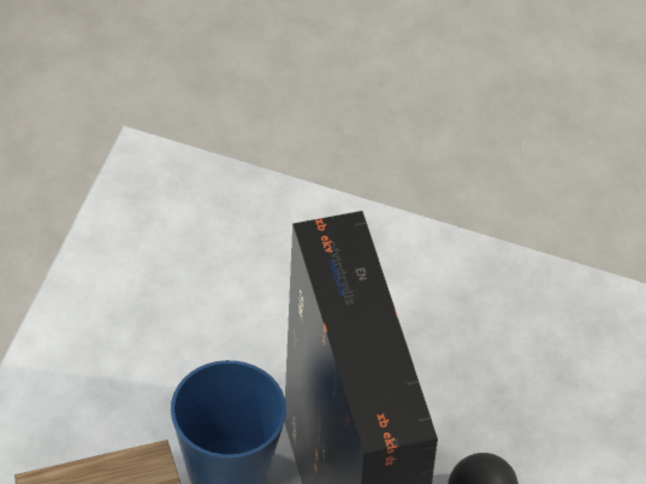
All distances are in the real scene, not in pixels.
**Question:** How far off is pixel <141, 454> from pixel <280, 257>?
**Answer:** About 0.9 ft

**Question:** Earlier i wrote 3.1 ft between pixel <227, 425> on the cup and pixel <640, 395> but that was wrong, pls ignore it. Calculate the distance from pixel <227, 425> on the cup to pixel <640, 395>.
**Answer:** About 1.1 ft

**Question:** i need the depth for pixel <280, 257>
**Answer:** About 7.4 ft

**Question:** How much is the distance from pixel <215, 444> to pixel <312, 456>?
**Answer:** About 0.4 ft

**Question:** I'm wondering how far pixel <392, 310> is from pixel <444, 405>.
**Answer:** About 1 ft

